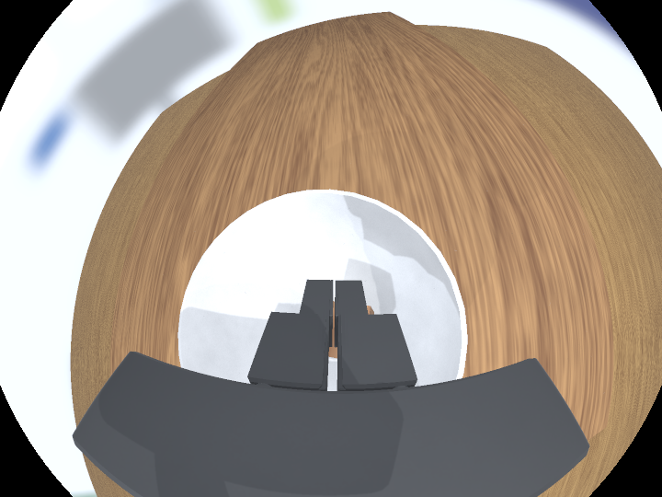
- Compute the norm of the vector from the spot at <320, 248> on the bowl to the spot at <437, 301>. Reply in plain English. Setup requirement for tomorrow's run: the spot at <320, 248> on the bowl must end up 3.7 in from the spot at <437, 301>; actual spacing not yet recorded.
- My estimate is 3.9 in.
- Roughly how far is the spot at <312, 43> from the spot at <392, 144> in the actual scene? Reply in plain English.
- Estimated: 25.2 in.
